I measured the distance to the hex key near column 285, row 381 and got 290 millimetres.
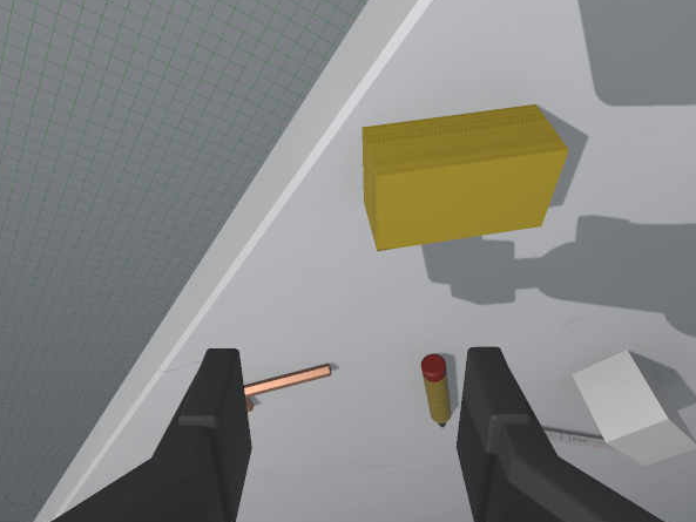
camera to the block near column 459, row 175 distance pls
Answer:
The depth is 162 millimetres.
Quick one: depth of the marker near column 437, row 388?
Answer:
308 millimetres.
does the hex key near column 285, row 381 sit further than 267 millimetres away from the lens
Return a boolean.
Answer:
True
